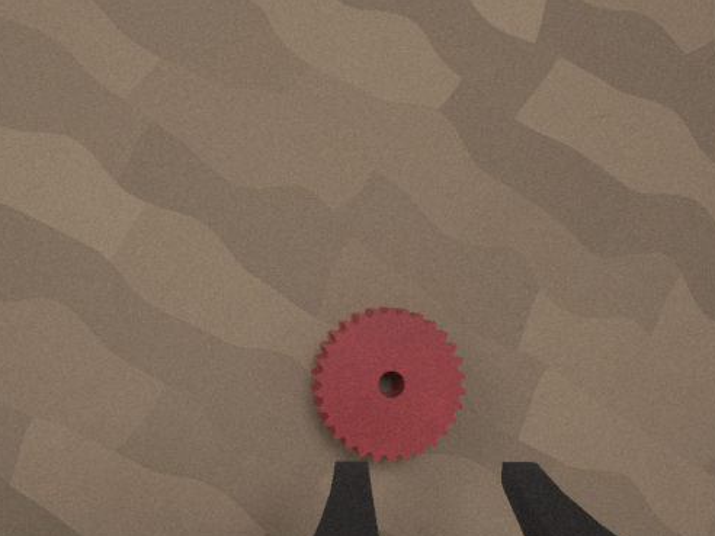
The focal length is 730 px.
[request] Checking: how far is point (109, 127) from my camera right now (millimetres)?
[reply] 196 mm.
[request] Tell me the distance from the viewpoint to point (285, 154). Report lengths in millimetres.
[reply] 204 mm.
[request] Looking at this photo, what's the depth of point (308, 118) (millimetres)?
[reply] 206 mm.
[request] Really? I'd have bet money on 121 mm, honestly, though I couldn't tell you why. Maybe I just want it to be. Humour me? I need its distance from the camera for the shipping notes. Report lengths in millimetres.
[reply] 206 mm.
